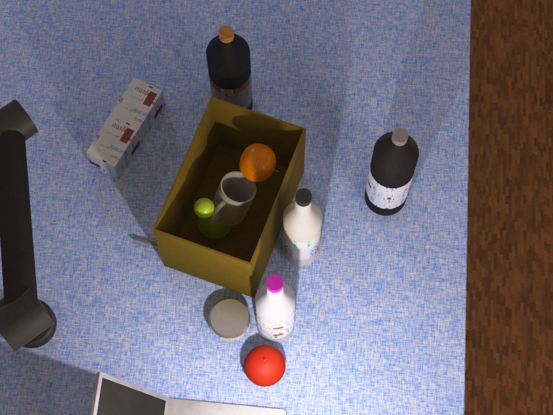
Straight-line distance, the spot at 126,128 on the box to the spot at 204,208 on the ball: 0.3 m.
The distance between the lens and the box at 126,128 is 2.3 m.
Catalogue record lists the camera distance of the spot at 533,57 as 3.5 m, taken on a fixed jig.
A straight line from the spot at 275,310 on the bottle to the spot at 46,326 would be 0.4 m long.
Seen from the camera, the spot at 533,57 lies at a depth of 3.5 m.
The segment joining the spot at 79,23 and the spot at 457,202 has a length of 1 m.
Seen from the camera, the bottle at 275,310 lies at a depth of 2 m.
